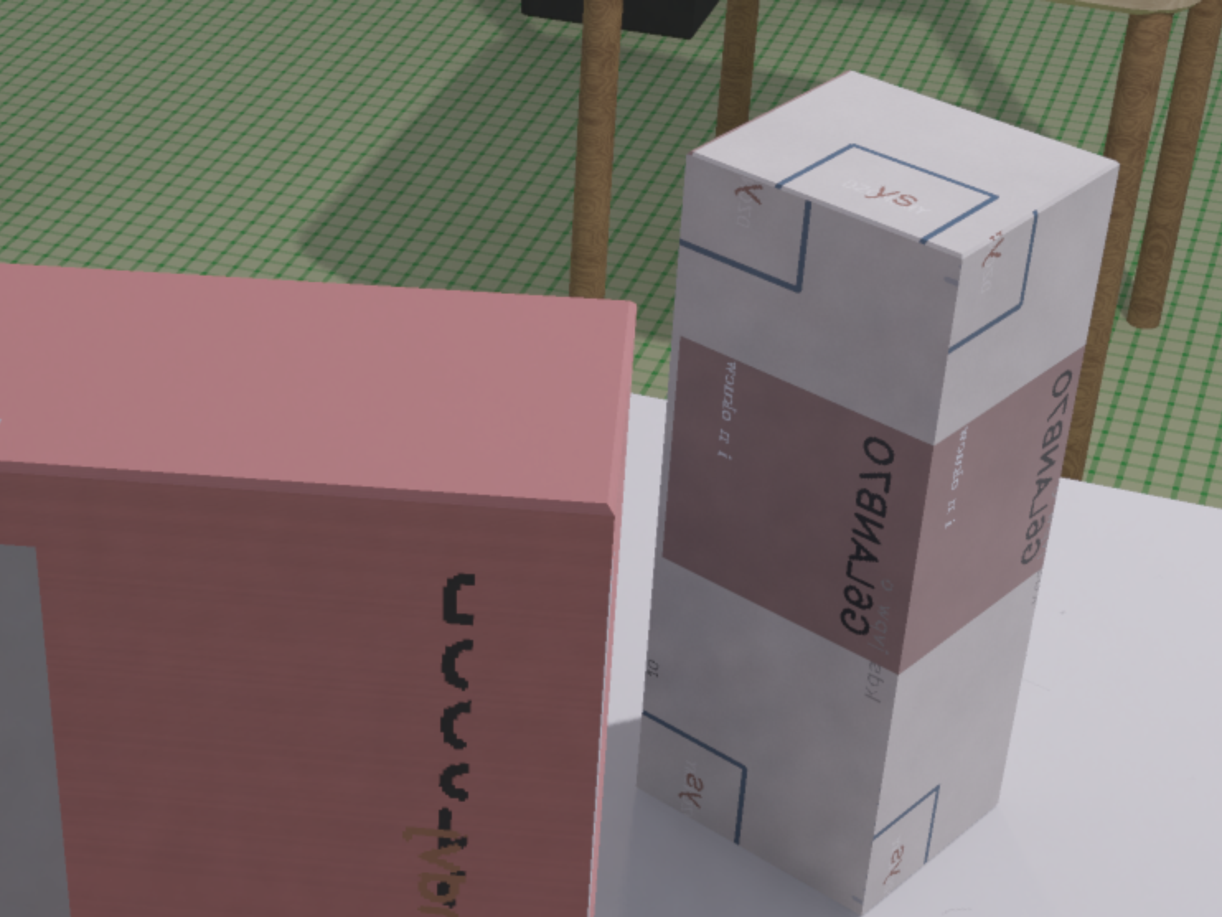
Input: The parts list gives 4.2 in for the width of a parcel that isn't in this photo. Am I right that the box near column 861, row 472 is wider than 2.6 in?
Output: Yes
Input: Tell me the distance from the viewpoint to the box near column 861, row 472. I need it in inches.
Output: 24.7 in
